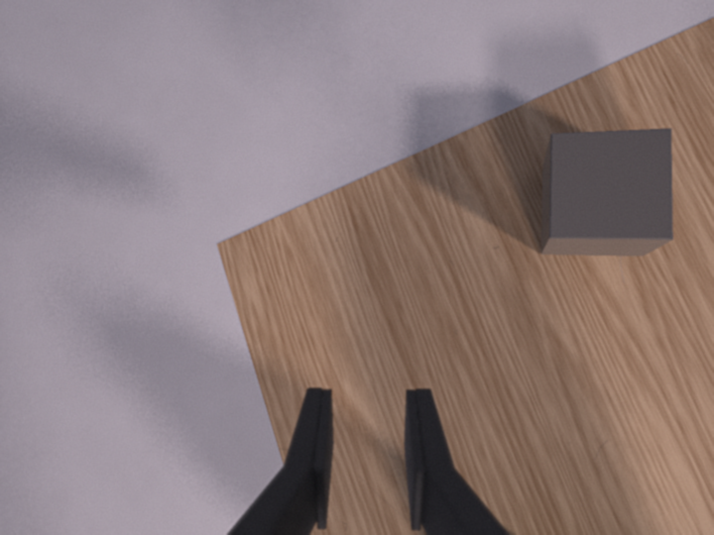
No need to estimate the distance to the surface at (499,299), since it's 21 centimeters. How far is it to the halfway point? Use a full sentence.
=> That comes to 10.5 centimeters.
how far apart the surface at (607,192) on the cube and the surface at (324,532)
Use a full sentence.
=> The straight-line distance between the surface at (607,192) on the cube and the surface at (324,532) is 17.6 centimeters.
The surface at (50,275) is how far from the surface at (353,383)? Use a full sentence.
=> Between the surface at (353,383) and the surface at (50,275), the distance is 18 centimeters.
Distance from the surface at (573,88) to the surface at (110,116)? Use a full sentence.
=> Going straight from the surface at (110,116) to the surface at (573,88) covers 23.5 centimeters.
